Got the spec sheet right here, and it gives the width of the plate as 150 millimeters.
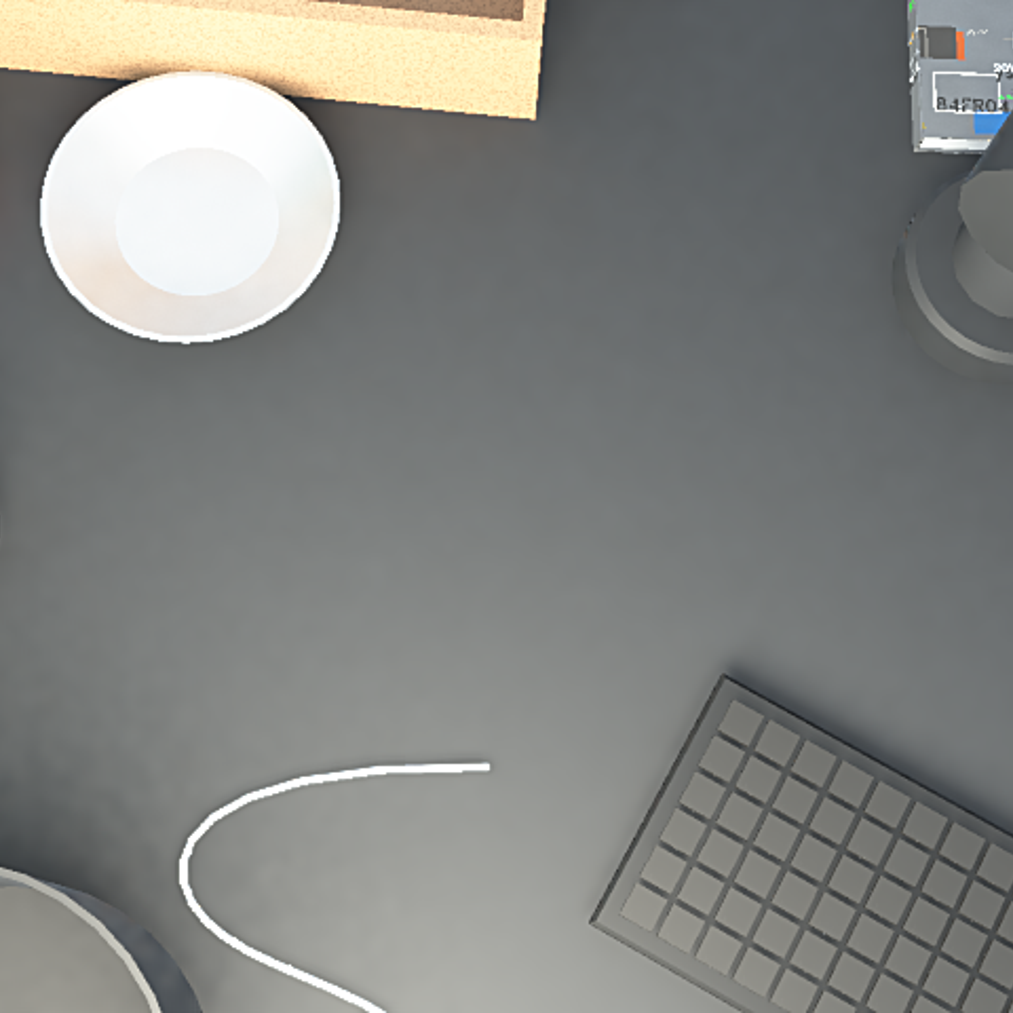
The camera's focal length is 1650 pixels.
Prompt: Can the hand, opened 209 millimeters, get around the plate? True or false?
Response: True

